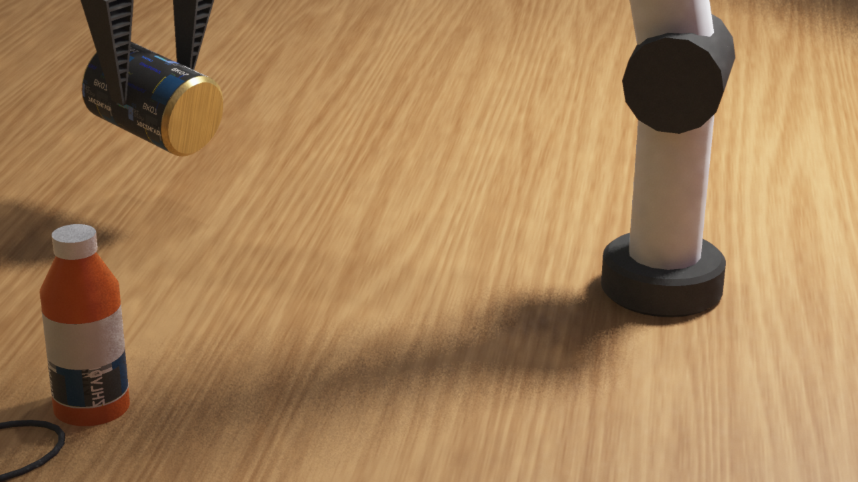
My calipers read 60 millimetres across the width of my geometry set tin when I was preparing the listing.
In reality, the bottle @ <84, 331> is 54 millimetres wide.
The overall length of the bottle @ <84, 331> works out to 147 millimetres.
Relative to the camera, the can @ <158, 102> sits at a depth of 1303 millimetres.
